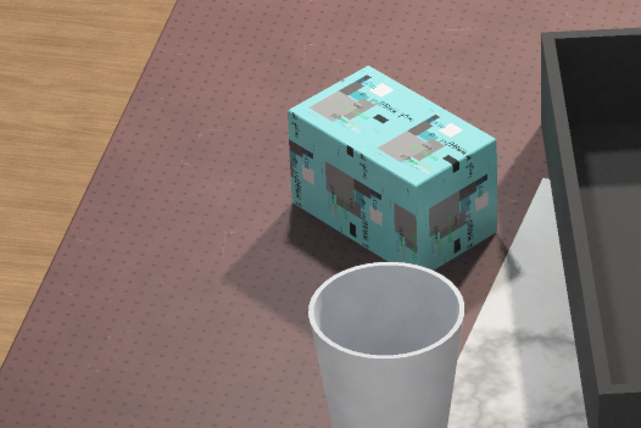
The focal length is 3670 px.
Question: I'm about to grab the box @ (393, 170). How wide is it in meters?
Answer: 0.1 m

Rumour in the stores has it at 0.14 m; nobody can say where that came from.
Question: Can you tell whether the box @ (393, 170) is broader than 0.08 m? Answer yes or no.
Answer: yes

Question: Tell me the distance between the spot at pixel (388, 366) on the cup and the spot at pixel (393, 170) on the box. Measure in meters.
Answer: 0.23 m

